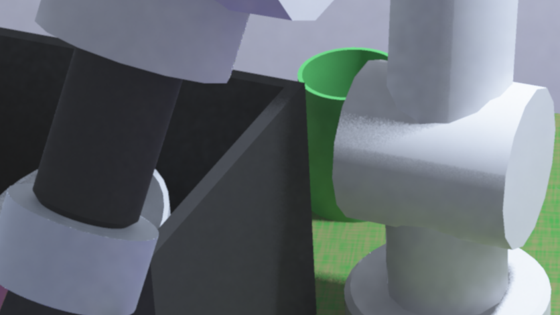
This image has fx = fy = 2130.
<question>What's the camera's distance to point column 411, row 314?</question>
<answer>129.7 cm</answer>
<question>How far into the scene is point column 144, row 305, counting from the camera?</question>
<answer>114 cm</answer>
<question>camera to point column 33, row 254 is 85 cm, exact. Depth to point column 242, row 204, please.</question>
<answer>133.5 cm</answer>
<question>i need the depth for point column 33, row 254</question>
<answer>85 cm</answer>
